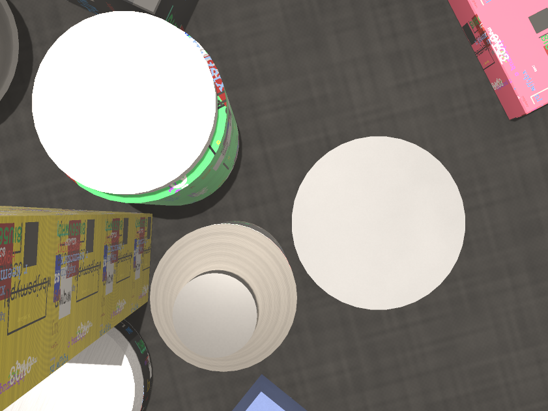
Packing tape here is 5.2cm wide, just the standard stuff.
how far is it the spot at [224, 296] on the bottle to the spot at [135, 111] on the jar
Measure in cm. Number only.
7.6
